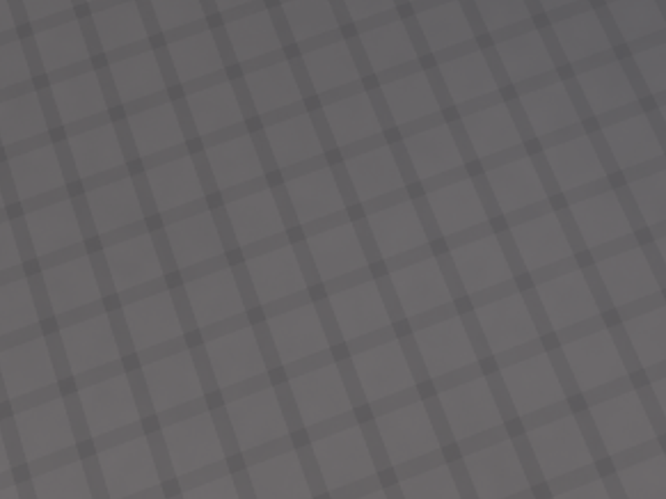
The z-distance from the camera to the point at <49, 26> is 212 millimeters.
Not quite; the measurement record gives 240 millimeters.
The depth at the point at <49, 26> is 240 millimeters.
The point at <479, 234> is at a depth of 217 millimeters.
